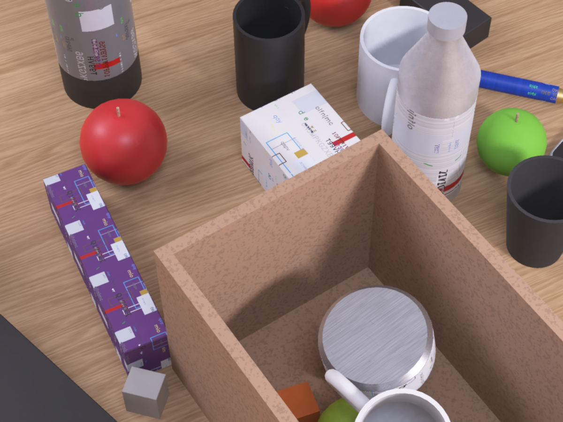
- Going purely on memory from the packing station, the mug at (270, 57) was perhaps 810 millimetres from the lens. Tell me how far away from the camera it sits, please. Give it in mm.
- 1109 millimetres
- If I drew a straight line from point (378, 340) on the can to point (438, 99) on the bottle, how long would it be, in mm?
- 209 millimetres
